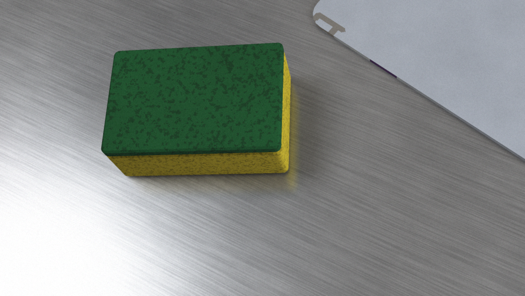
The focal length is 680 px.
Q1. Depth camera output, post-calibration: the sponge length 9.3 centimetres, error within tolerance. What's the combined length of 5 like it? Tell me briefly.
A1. That comes to 46.5 centimetres.

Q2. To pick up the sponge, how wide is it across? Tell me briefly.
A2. In reality, the sponge is 6.6 centimetres wide.

